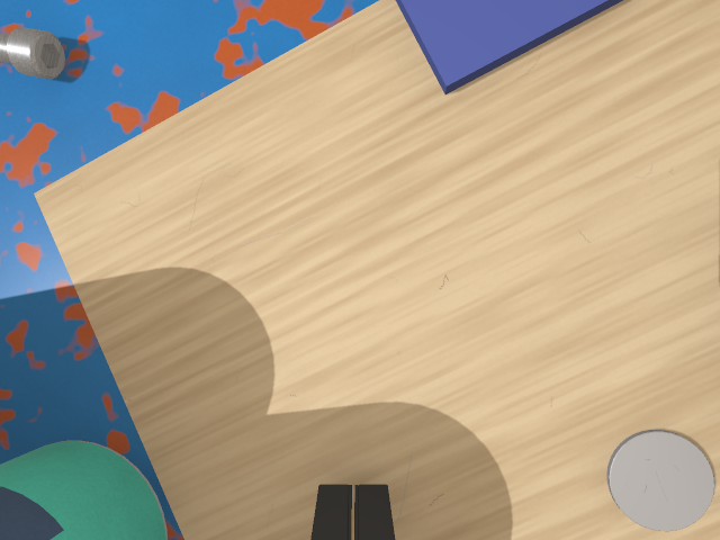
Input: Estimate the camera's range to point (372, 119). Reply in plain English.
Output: About 13.1 centimeters.
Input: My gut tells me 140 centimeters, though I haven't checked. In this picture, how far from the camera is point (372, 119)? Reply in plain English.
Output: It's about 13.1 centimeters away.
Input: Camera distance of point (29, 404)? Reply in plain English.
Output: 14 centimeters, roughly.
